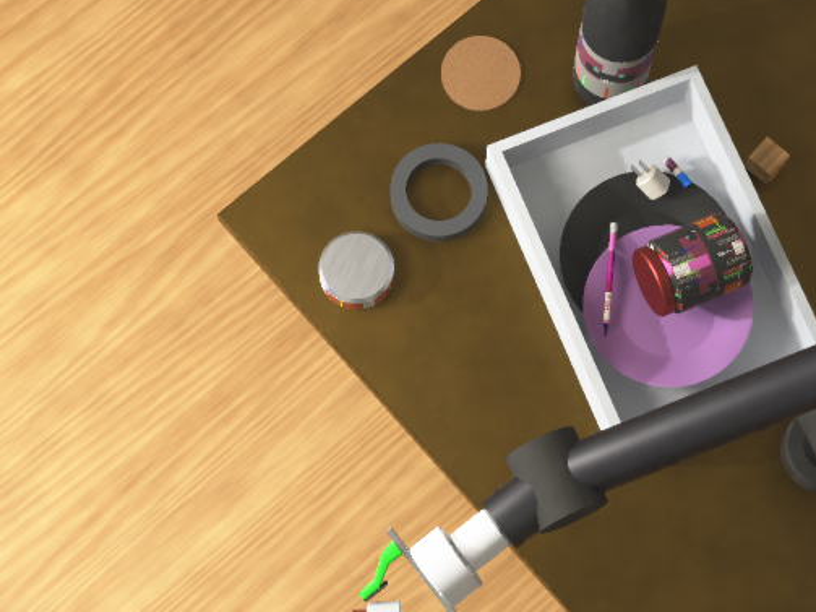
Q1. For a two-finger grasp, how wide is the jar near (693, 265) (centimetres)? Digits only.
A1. 9

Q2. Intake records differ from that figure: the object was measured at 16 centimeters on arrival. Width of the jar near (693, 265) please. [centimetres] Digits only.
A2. 16

